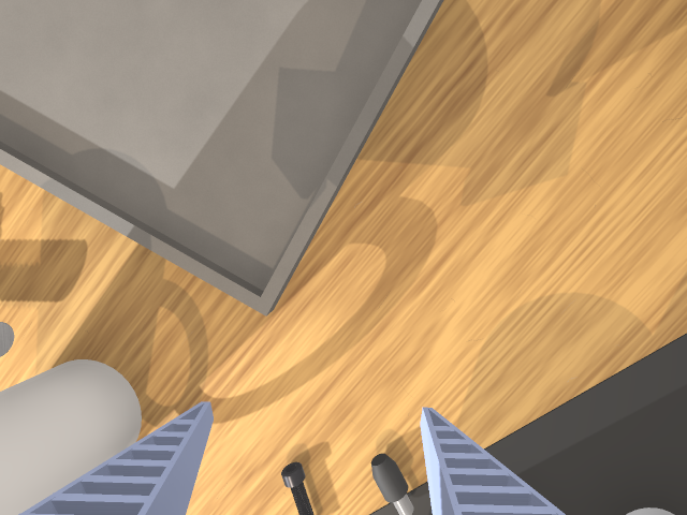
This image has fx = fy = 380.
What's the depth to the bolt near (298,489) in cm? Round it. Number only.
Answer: 22
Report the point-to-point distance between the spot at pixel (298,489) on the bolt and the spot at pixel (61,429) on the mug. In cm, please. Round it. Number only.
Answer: 12
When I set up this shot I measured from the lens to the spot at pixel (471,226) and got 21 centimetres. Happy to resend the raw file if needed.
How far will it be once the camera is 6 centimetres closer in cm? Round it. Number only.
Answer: 15
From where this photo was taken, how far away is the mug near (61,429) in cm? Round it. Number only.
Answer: 18
